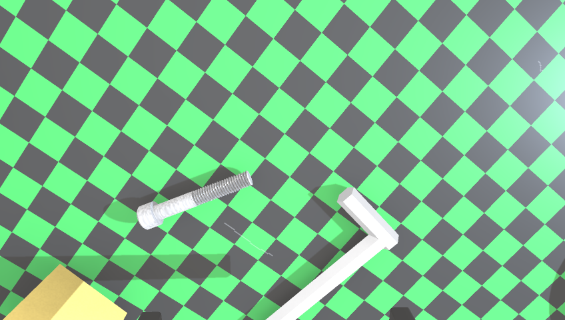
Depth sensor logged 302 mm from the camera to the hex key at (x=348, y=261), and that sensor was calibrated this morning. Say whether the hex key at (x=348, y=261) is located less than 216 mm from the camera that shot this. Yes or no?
no
